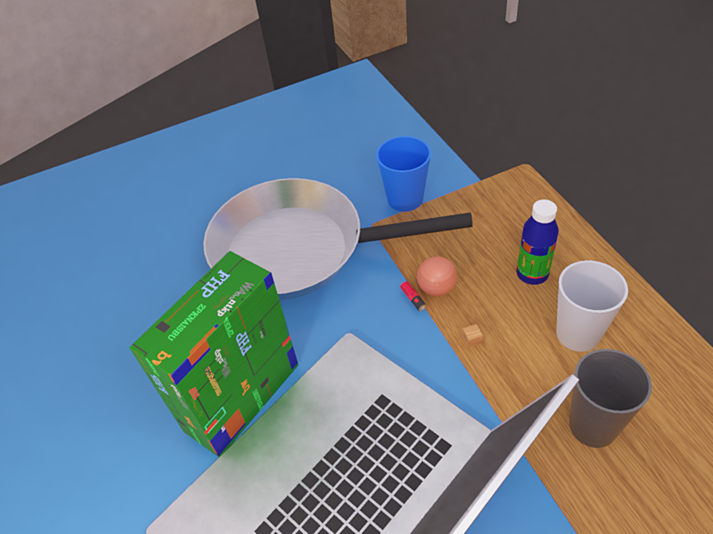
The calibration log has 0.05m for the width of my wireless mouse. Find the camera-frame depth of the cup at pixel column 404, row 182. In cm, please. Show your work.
True size ≈ 7.0 cm
Edges: (381, 173), (427, 173)
Size in the image = 427 - 381 = 46 px
Focal length ≈ 650 px
Depth = focal length · true size / size in the image = 650 · 7.0 / 46 = 98.9 cm
